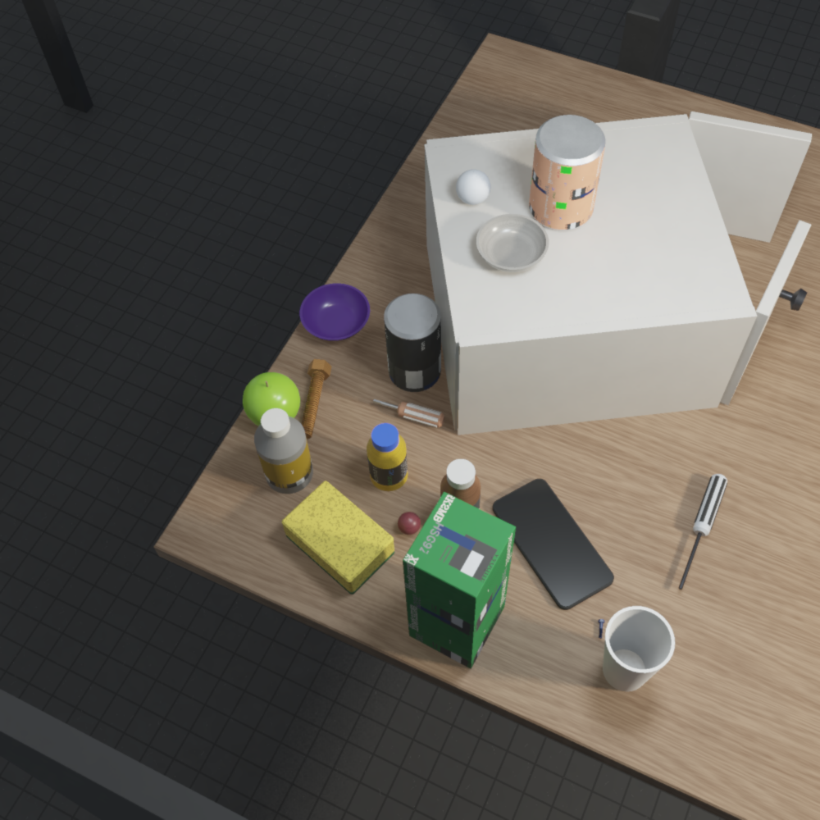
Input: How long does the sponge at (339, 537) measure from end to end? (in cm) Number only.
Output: 11.5
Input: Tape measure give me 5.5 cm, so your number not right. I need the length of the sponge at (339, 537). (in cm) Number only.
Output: 5.5
